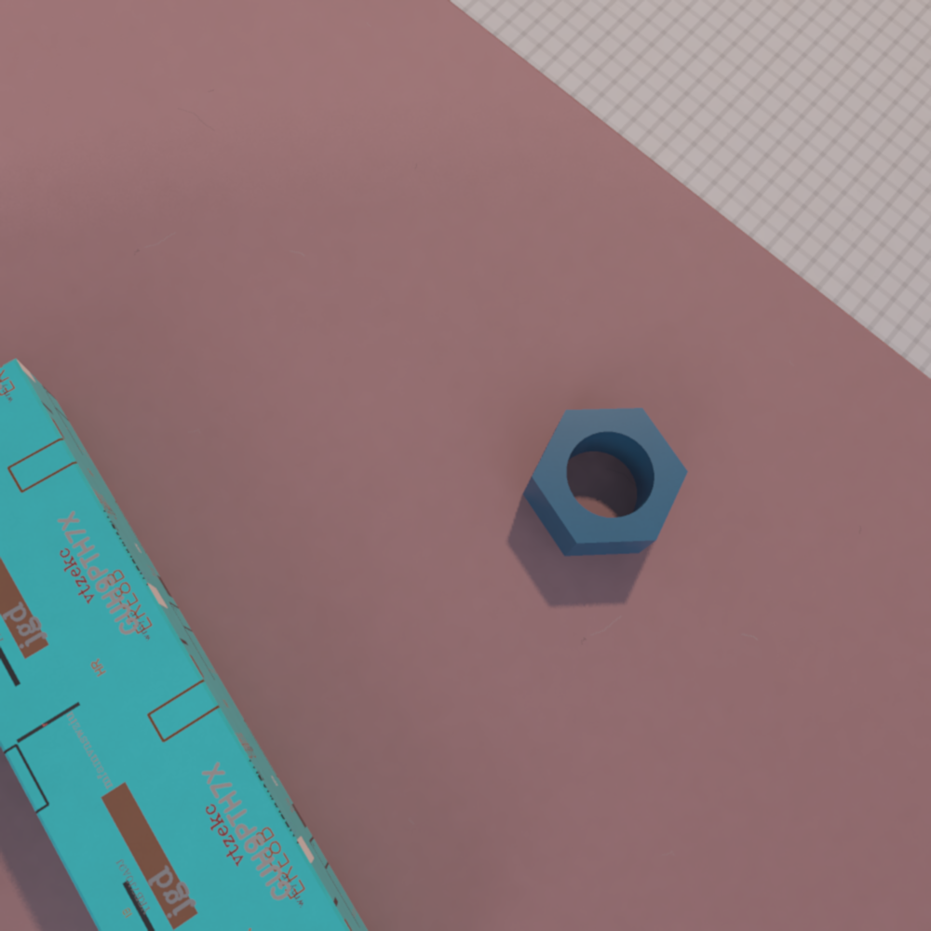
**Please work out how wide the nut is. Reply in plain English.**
Measured across, the nut comes to 3.8 centimetres.

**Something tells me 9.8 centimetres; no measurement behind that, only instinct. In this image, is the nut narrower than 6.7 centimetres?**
Yes

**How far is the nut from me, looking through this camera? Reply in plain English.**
The depth of the nut is 28.9 centimetres.

